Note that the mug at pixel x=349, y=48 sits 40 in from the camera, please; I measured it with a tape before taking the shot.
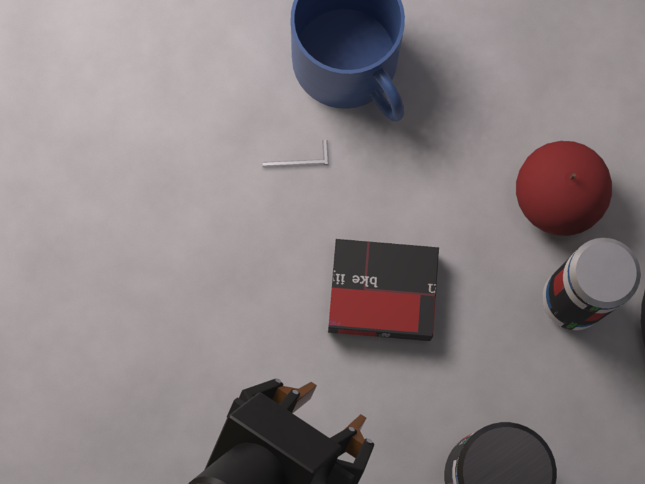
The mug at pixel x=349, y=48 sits 40 in from the camera.
